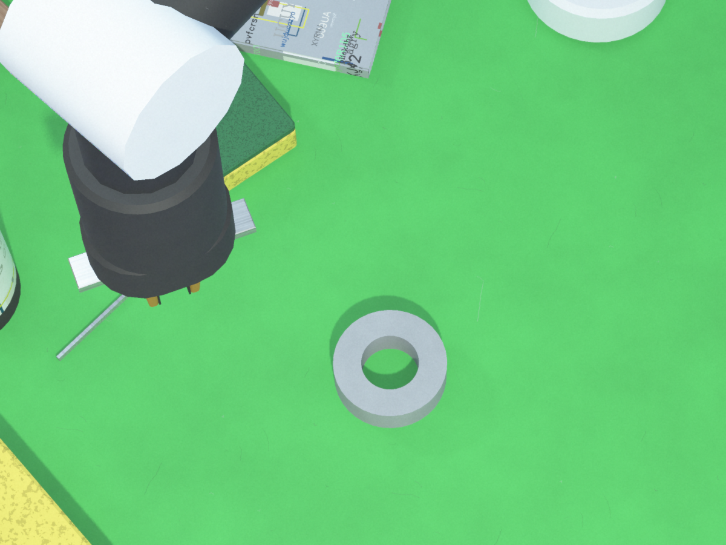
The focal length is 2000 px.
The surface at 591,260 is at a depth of 1.149 m.
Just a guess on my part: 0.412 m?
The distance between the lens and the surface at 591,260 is 1.149 m.
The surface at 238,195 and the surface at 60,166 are 0.108 m apart.
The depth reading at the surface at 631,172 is 1.172 m.
